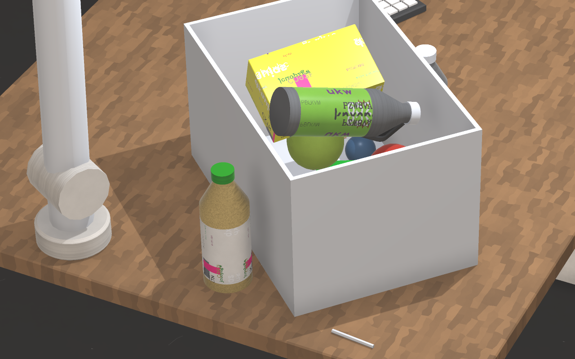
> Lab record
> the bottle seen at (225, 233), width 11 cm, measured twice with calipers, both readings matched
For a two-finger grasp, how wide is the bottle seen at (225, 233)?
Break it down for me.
Real size = 11.0 cm, as given
Answer: 11.0 cm
